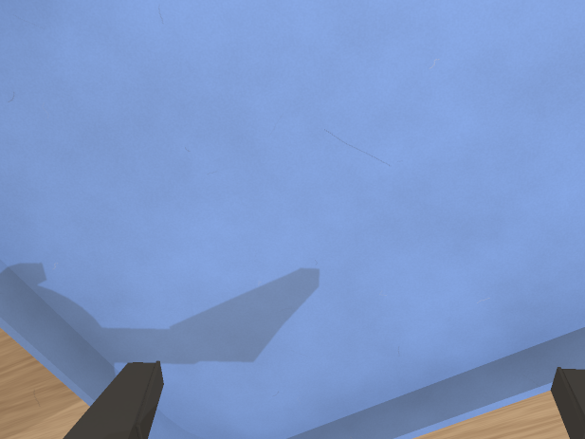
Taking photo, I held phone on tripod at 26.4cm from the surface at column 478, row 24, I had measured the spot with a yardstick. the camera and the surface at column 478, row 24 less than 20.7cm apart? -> no
